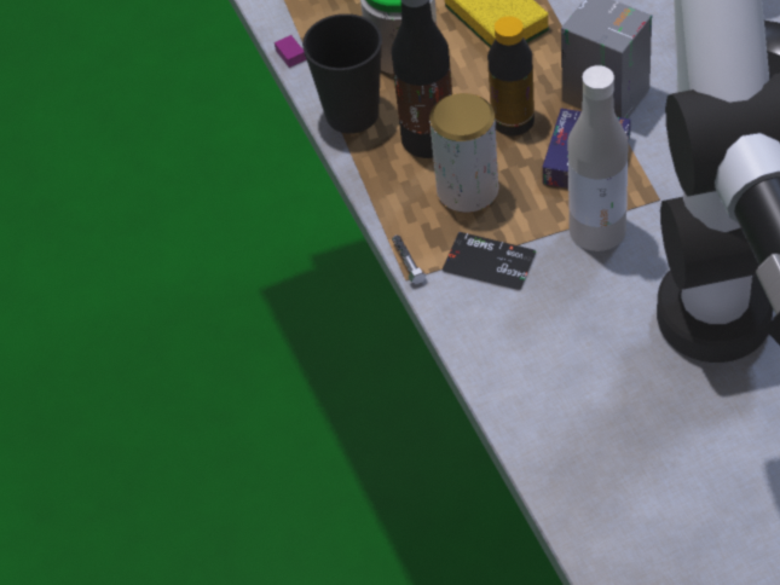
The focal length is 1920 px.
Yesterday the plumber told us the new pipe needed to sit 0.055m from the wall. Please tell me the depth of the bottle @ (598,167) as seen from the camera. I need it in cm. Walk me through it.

Real size ≈ 5.7 cm
Edges: (568, 158), (627, 158)
Size in pixels = 627 - 568 = 59 px
Distance = focal length × real size / size in pixels = 1920 × 5.7 / 59 = 185.5 cm
